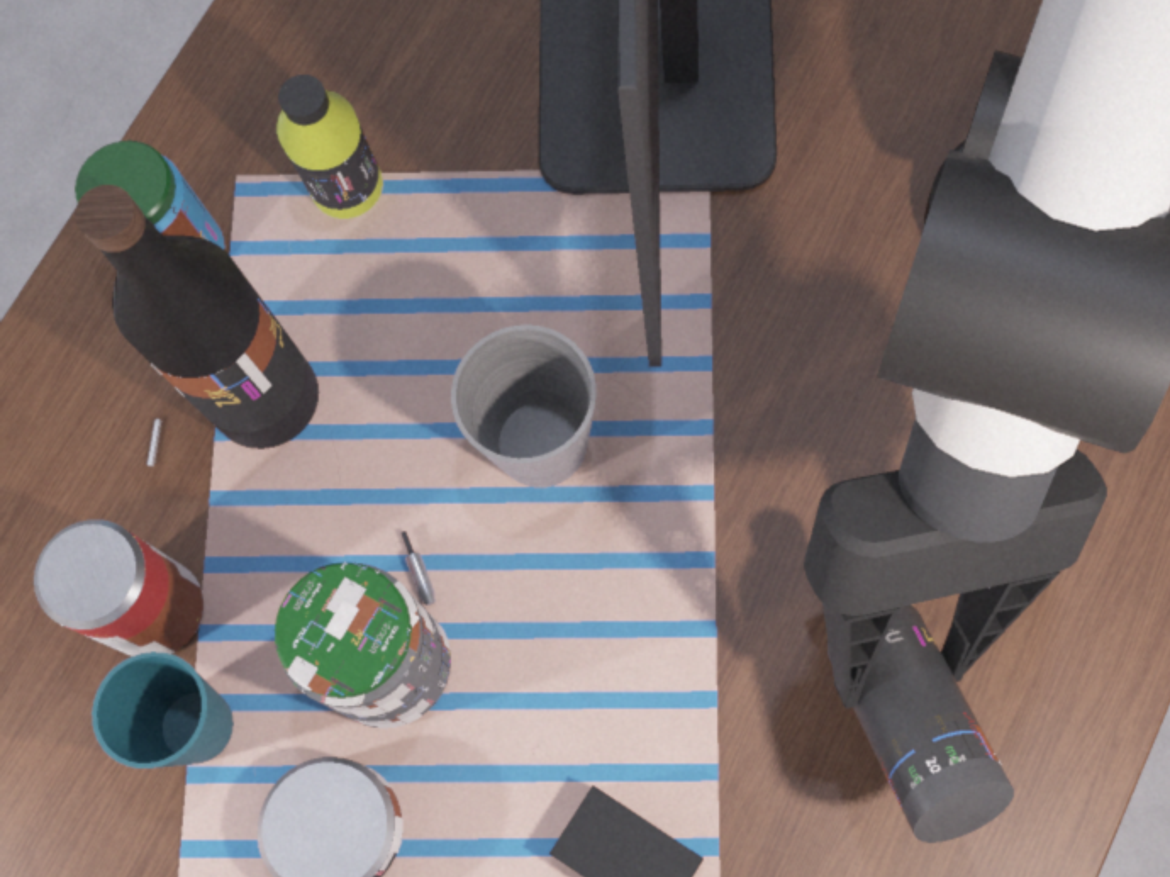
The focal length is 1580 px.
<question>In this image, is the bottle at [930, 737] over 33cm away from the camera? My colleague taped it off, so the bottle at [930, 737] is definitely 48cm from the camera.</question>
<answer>Yes</answer>
